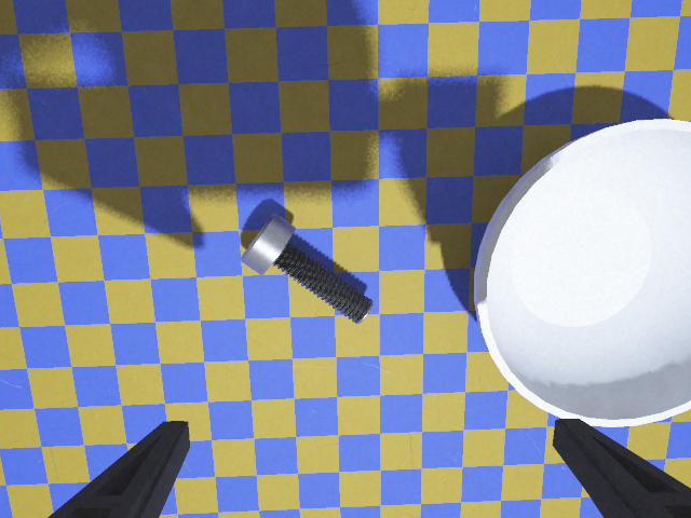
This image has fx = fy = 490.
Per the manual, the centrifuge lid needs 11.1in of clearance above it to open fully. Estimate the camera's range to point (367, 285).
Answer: 8.1in
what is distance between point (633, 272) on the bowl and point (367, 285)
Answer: 4.3in
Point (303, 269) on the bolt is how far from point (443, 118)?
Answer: 3.1in
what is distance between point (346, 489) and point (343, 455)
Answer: 0.7in
